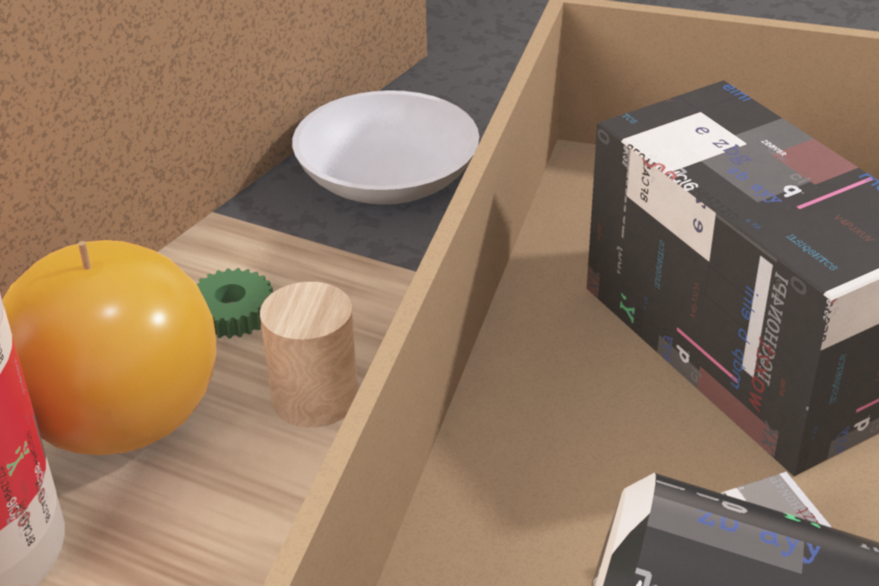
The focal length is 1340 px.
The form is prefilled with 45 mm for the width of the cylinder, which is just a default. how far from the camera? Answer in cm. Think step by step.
Real span ≈ 3.2 cm
Edge pixels: (265, 358), (354, 351)
Span in pixels = √((354 - 265)² + (358 - 351)²) = 89 px
Distance from the camera = focal length × real span / span in pixels = 1340 × 3.2 / 89 = 48.2 cm
